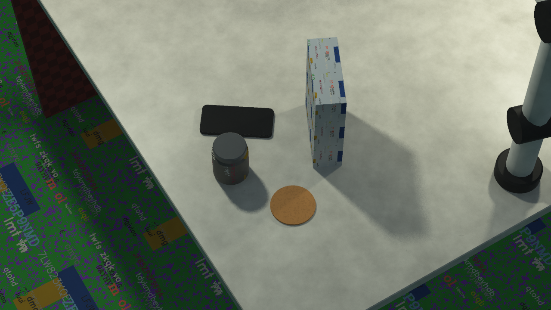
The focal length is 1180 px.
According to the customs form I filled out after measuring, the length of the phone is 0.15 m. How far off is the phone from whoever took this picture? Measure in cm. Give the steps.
Real span = 15.0 cm (your figure)
Opposite edges: (201, 119), (272, 123)
Apparent span = √((272 − 201)² + (123 − 119)²) = 71 px
Distance = focal length × real span ÷ apparent span = 1180 × 15.0 ÷ 71 = 249.3 cm
